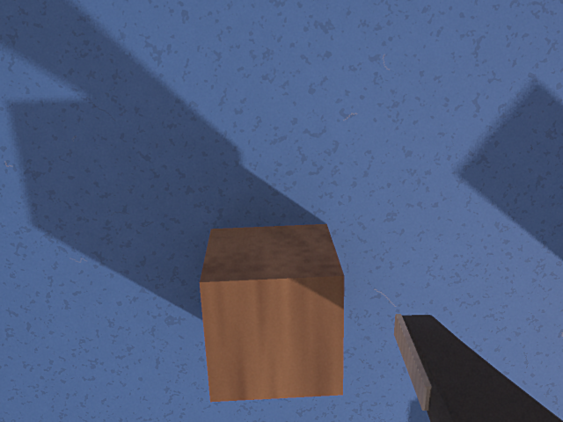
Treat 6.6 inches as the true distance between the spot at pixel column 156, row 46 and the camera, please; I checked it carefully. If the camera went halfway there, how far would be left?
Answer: 3.3 inches
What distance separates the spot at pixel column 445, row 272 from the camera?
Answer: 7.8 inches
